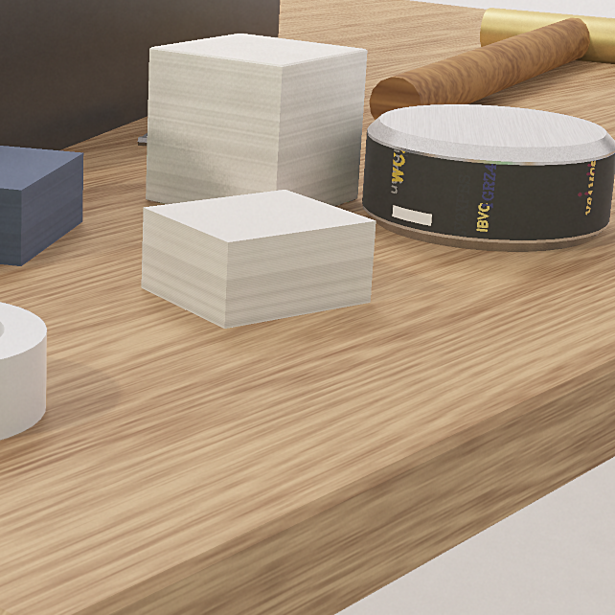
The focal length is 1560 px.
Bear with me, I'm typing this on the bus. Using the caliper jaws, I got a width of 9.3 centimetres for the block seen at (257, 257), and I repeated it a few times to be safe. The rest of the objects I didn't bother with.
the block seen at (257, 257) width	9.3 centimetres
